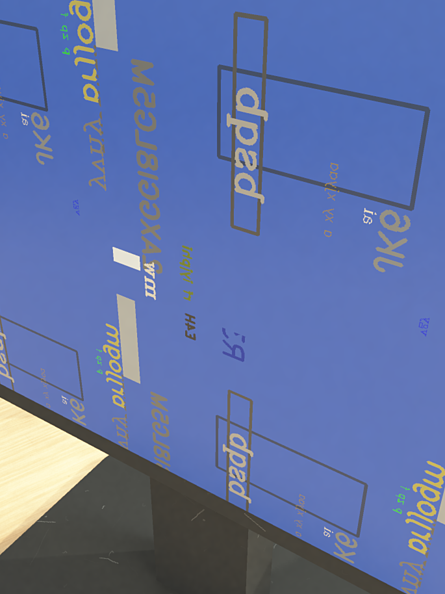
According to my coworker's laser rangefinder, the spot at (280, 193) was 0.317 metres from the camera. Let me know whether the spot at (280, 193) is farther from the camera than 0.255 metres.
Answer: Yes
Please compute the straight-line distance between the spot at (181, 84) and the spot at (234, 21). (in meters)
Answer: 0.039 metres
